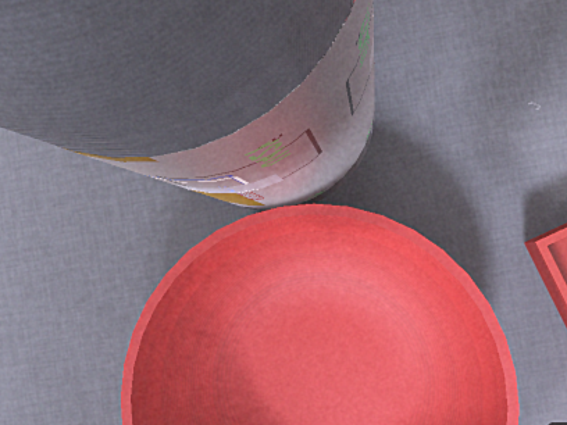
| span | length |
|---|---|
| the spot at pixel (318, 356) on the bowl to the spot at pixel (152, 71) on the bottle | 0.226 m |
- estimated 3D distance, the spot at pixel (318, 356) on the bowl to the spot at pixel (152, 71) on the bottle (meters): 0.226
